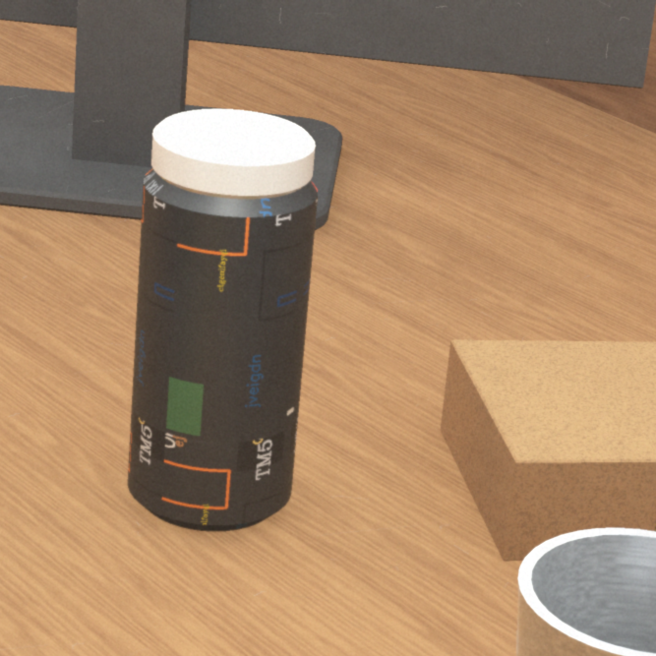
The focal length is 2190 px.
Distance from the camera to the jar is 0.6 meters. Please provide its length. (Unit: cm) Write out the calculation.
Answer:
Depth = 60.0 cm (your figure)
Edges: (204, 530), (236, 110)
Size in pixels = √((236 − 204)² + (530 − 110)²) = 421 px
Physical size = depth × size in pixels / focal length = 60.0 × 421 / 2190 = 11.5 cm
